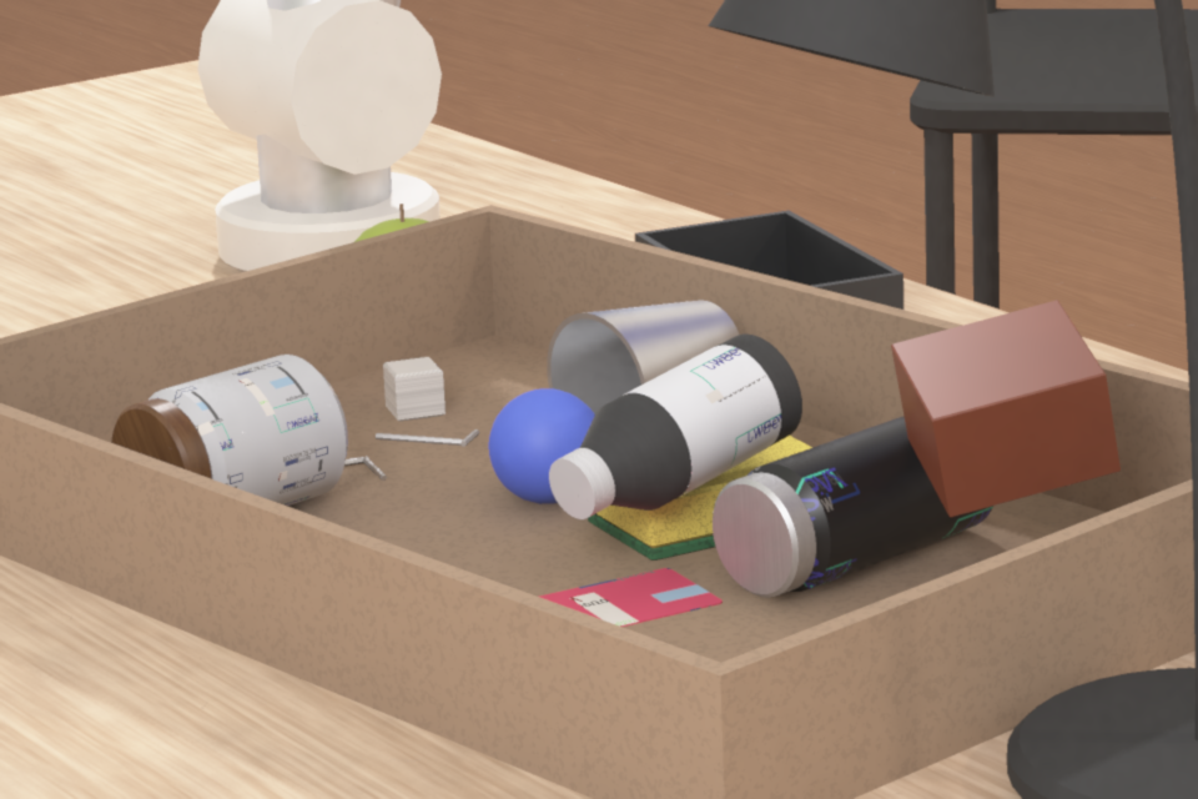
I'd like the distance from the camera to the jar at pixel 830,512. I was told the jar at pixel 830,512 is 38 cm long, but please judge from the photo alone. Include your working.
True size: about 10.4 cm
Opposite edges: (718, 552), (926, 474)
Size in pixels = sqrt((926 - 718)^2 + (552 - 474)^2) = 222 px
Focal length: about 3860 px
Depth = focal length * true size / size in pixels = 3860 * 10.4 / 222 = 180.8 cm
